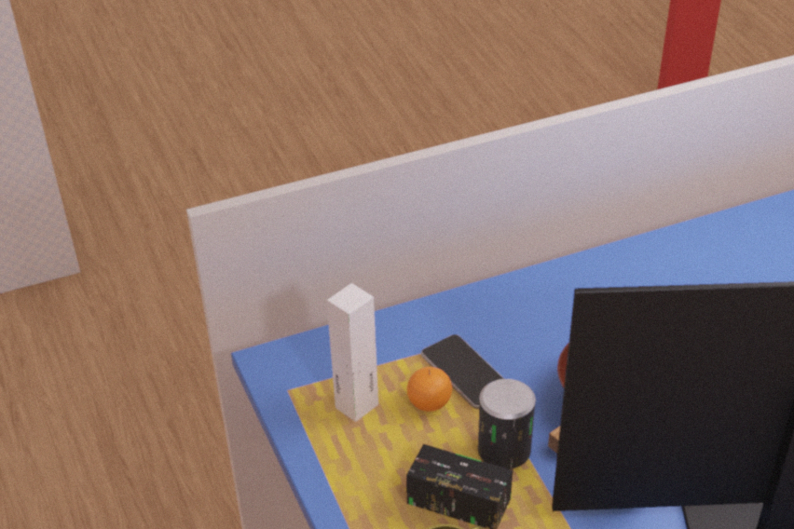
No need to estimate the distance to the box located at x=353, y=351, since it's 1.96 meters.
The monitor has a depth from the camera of 1.72 meters.
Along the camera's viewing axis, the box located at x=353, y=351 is 1.96 meters out.
